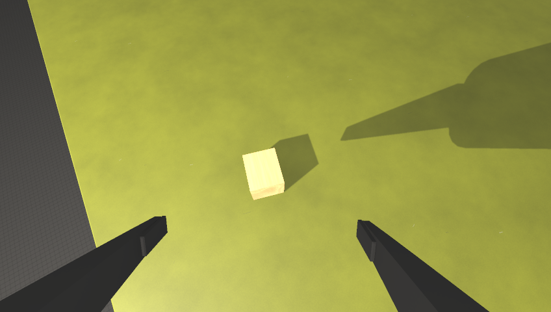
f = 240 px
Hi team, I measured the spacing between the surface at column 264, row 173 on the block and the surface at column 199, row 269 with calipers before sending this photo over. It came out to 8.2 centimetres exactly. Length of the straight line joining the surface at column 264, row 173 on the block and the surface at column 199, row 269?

8.2 centimetres

